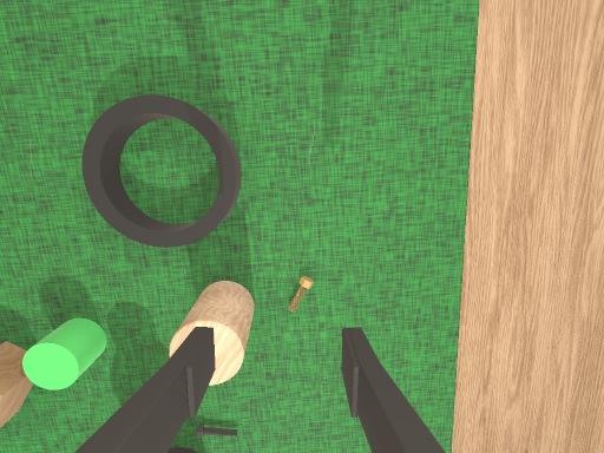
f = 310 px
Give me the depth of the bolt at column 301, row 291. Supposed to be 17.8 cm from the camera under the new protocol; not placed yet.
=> 23.9 cm
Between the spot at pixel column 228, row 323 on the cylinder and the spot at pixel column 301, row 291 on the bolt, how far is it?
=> 7 cm
